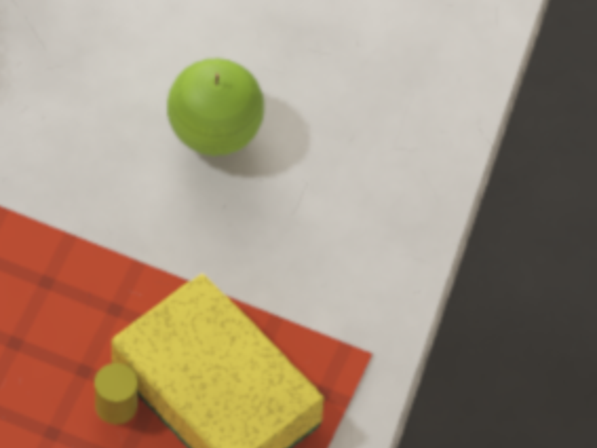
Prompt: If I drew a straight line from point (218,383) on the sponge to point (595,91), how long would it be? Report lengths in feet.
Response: Estimated: 3.9 feet.

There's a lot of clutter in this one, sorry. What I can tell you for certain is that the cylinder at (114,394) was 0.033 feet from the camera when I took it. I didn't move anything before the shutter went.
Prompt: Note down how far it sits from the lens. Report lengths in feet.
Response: It looks closer to 8.5 feet, so I'd double-check that 0.033 feet.

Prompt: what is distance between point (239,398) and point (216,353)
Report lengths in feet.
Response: ~0.1 feet

